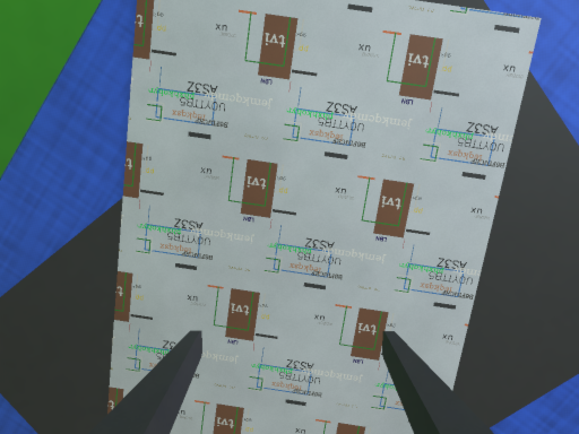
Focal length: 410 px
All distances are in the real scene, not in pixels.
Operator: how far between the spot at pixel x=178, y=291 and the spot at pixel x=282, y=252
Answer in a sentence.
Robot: I'd say 0.067 metres.
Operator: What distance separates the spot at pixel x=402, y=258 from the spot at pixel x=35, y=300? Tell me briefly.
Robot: 0.222 metres or so.
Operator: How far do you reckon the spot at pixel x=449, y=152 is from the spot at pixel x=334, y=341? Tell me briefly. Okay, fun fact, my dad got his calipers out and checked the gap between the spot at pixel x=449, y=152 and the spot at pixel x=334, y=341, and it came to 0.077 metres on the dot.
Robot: 0.077 metres, as you mentioned.
